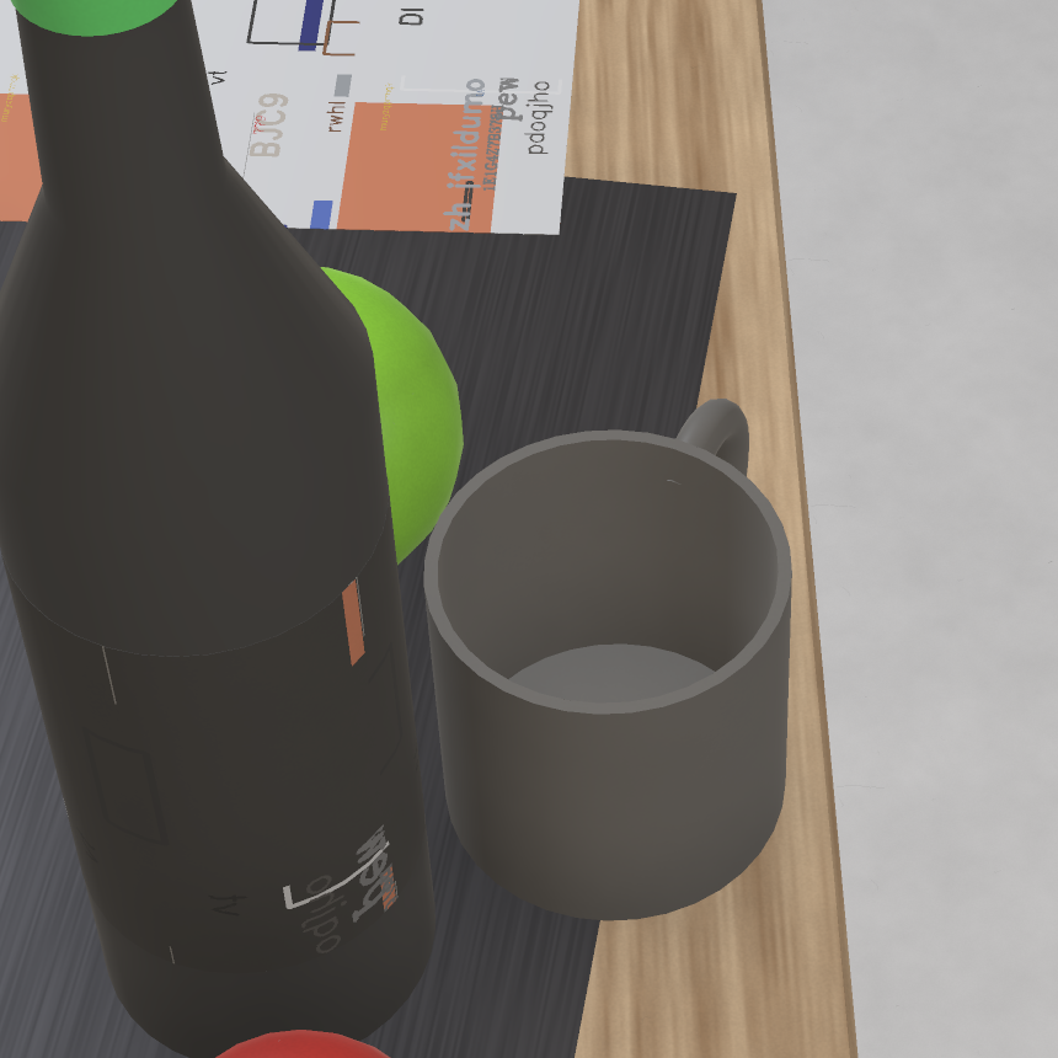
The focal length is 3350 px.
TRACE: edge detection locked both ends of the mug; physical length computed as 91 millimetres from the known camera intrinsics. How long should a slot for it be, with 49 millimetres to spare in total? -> 140 millimetres
